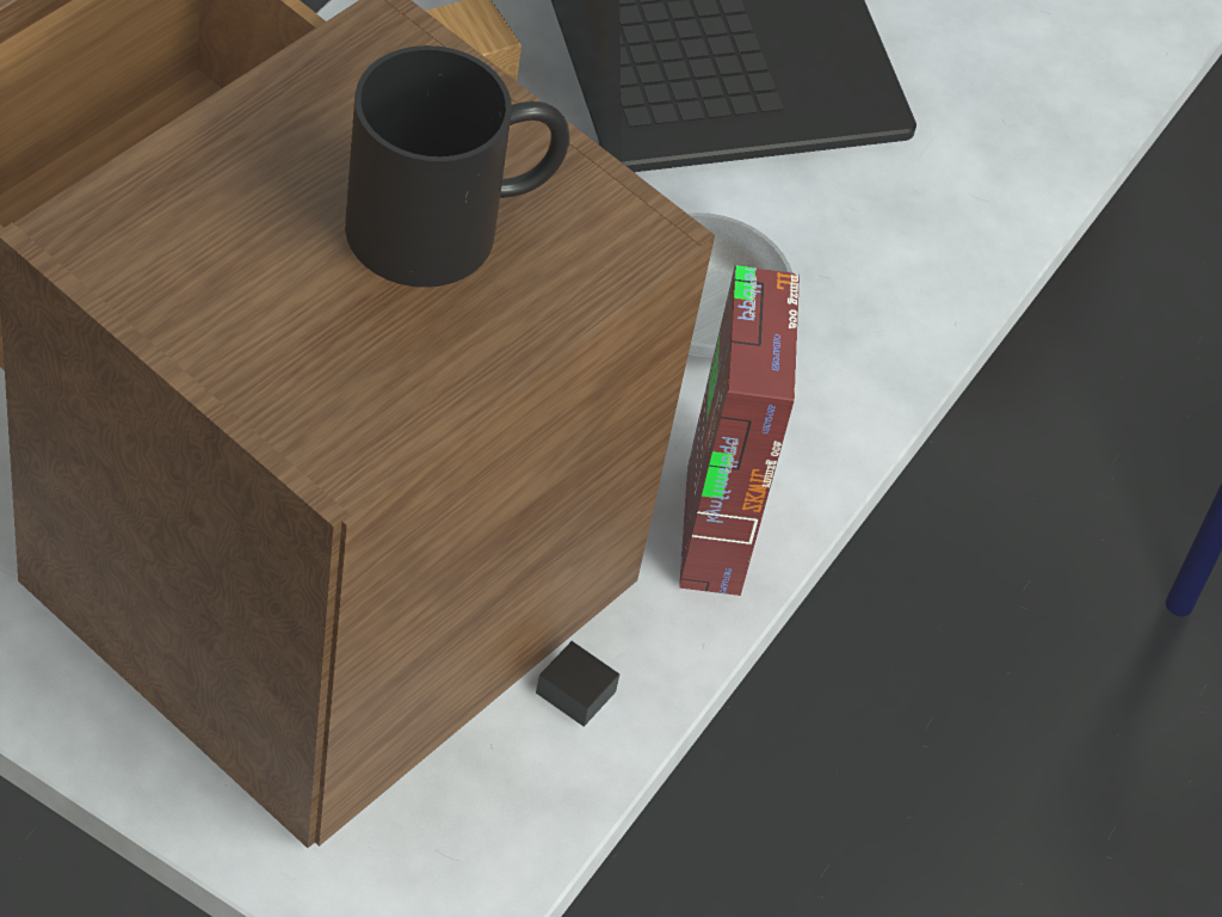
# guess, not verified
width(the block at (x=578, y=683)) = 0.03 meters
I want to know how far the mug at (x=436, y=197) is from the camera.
The mug at (x=436, y=197) sits about 1.5 meters away.

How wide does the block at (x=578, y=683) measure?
Something like 0.04 meters.

